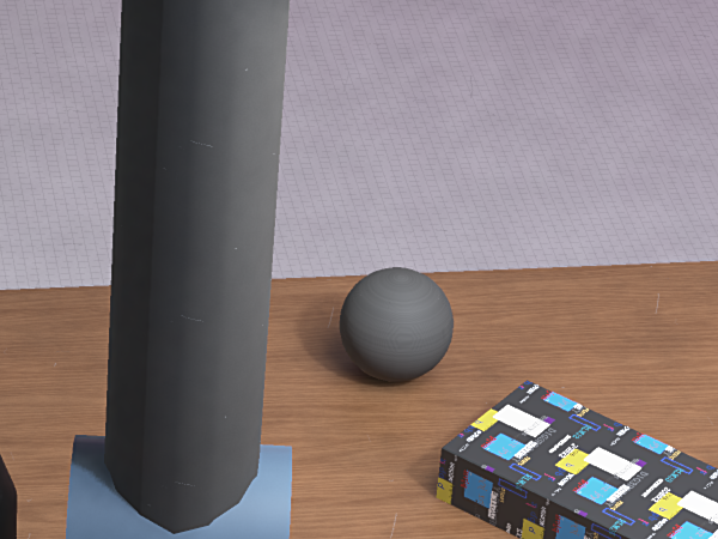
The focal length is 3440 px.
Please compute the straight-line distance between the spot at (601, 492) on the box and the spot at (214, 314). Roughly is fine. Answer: roughly 0.4 m
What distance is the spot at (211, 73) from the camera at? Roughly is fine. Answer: roughly 1.6 m
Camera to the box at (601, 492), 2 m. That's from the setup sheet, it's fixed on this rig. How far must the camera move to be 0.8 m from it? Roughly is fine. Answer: 1.2 m
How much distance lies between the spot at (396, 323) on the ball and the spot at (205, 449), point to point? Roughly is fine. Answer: roughly 0.4 m
